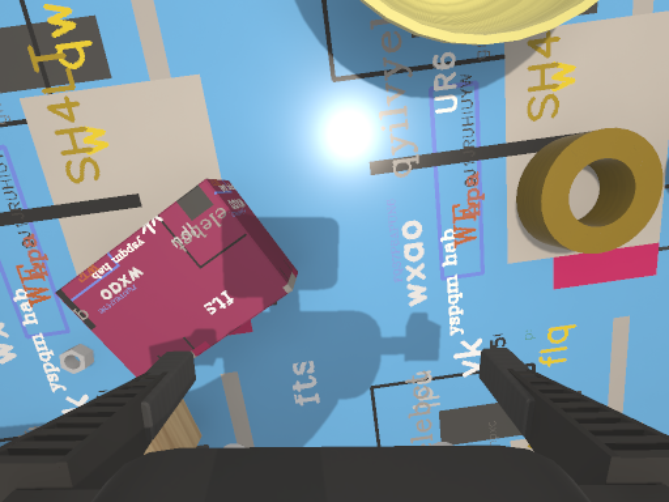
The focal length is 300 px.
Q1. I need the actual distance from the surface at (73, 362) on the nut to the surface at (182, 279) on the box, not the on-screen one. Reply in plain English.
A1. 0.101 m or so.

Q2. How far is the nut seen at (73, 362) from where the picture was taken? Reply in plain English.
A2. Maybe 0.169 m.

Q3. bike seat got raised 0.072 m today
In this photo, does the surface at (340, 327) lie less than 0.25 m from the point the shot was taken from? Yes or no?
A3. yes

